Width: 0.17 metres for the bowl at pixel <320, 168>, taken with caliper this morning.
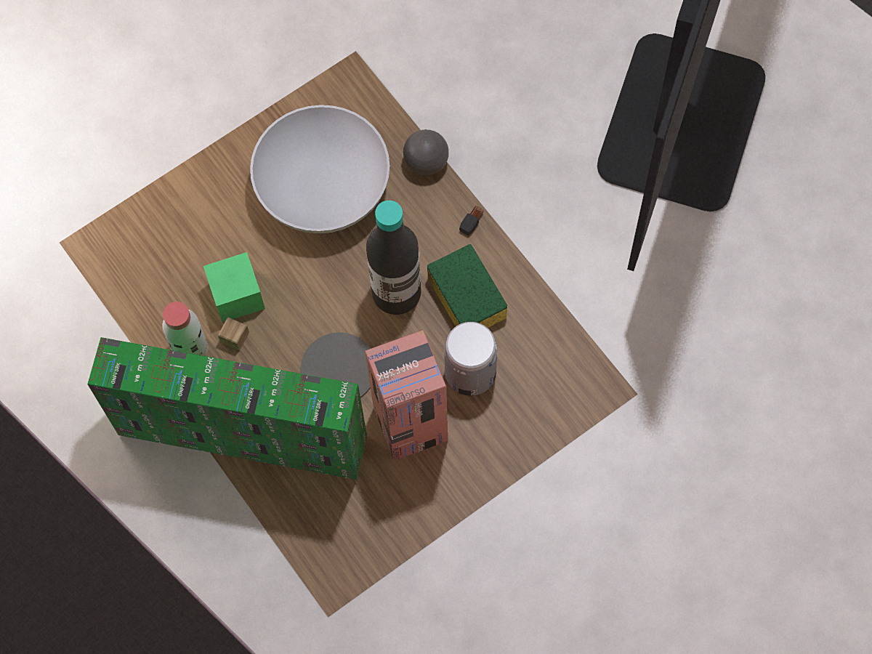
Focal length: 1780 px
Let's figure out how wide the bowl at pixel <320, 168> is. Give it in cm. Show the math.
Actual size ≈ 17.0 cm (as stated)
So the width is 17.0 cm.
